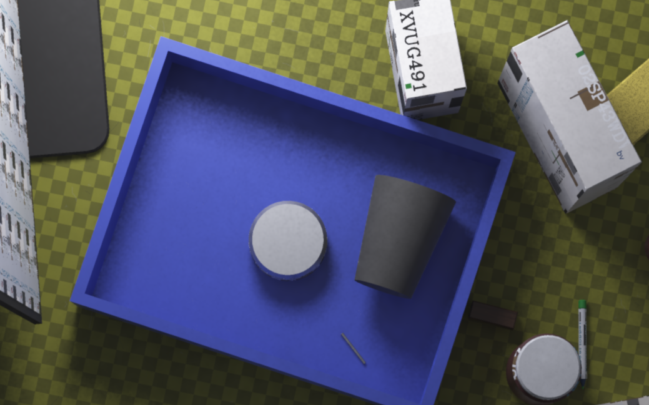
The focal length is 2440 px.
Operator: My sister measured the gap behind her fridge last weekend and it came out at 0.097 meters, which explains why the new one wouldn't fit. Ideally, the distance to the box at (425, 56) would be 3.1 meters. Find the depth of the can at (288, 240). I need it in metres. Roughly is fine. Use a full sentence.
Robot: The camera sees the can at (288, 240) at a depth of 2.6 meters.
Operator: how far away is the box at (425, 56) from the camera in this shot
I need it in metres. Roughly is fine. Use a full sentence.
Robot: The range from the camera to the box at (425, 56) is 2.5 meters.
